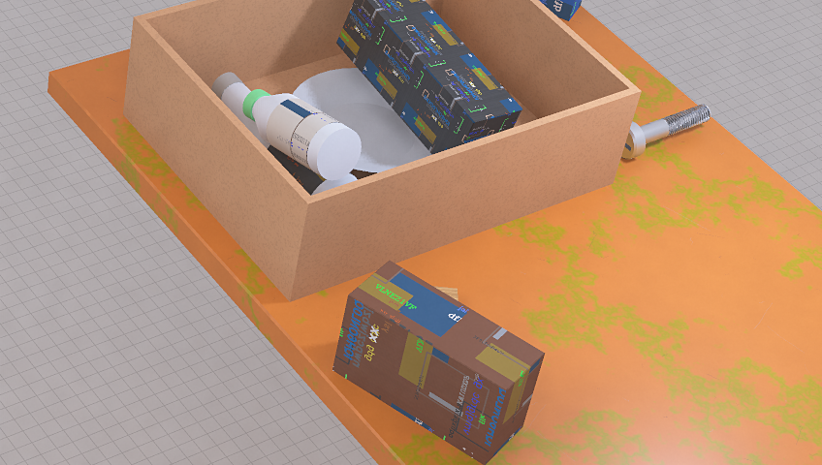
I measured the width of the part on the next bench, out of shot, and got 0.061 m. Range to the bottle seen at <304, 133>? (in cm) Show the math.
Physical size: about 5.0 cm
Edge pixels: (286, 154), (314, 107)
Size in the image = sqrt((314 - 286)^2 + (154 - 107)^2) = 55 px
Focal length: about 2110 px
Depth = focal length * physical size / size in the image = 2110 * 5.0 / 55 = 191.8 cm
